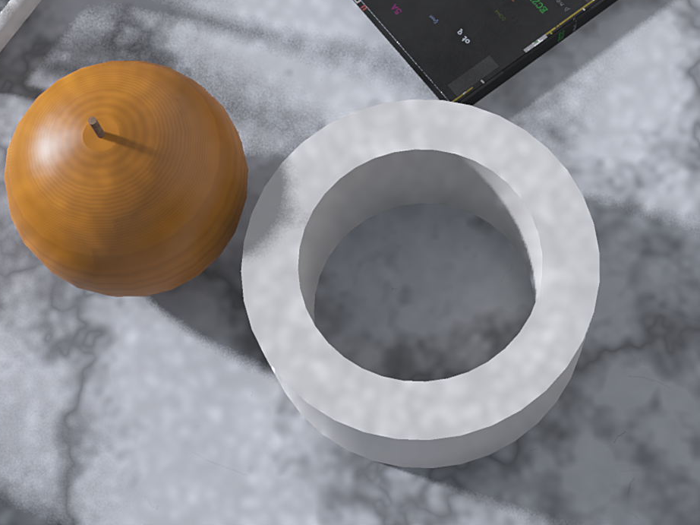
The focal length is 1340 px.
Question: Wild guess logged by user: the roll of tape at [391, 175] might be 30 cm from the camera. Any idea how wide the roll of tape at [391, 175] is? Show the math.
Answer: Distance from the camera ≈ 41.3 cm
Edges: (267, 360), (585, 201)
Size in the image = √((585 - 267)² + (360 - 201)²) = 356 px
Actual size = distance from the camera × size in the image / focal length = 41.3 × 356 / 1340 = 11.0 cm
